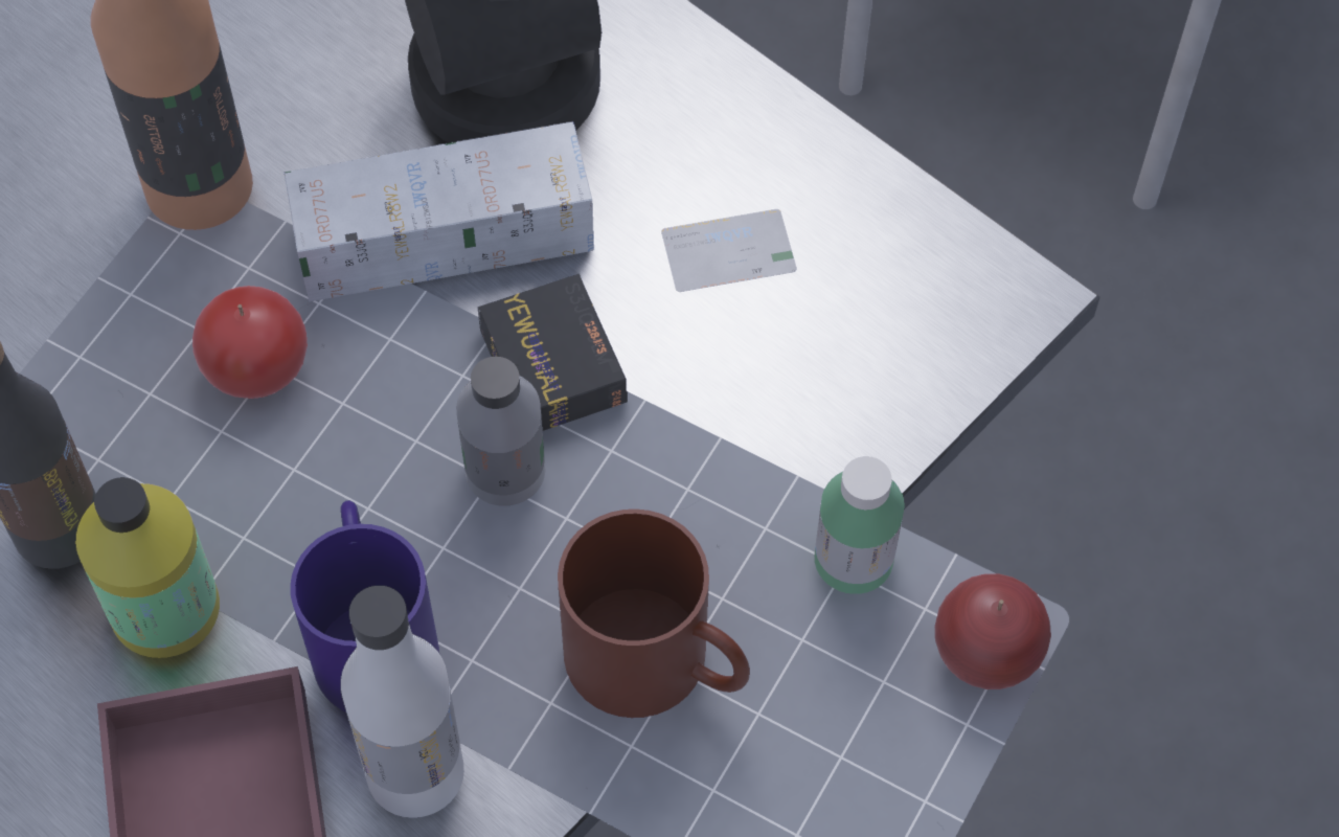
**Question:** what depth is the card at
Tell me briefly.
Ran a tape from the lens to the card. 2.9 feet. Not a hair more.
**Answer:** The scene depth at the card is 2.9 feet.

